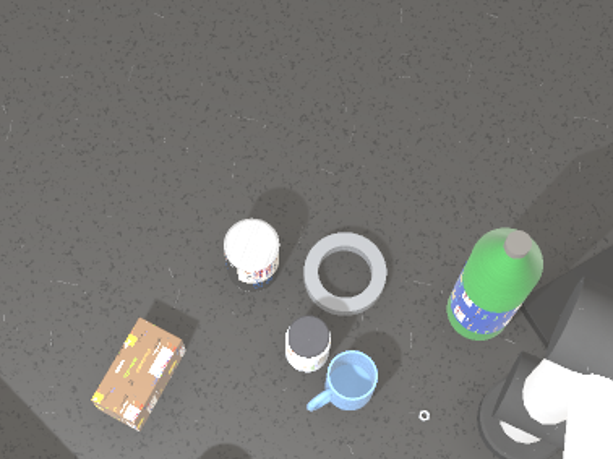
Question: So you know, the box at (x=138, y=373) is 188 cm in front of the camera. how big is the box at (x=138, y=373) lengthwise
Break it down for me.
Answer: Distance = 188.0 cm (as stated)
Edges: (114, 418), (163, 332)
Apparent size = √((163 − 114)² + (418 − 332)²) = 99 px
Focal length ≈ 1250 px
Physical size = distance × apparent size / focal length = 188.0 × 99 / 1250 = 14.9 cm
